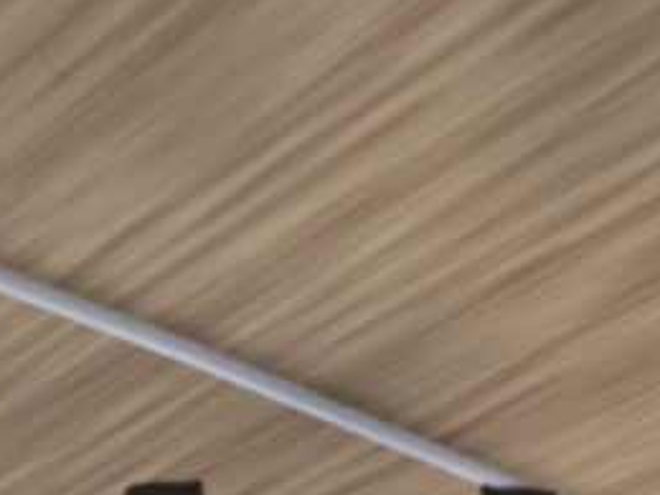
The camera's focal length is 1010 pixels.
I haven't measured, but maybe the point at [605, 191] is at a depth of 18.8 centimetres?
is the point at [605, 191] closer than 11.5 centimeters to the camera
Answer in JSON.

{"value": false}

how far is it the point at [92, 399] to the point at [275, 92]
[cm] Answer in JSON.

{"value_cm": 6.4}

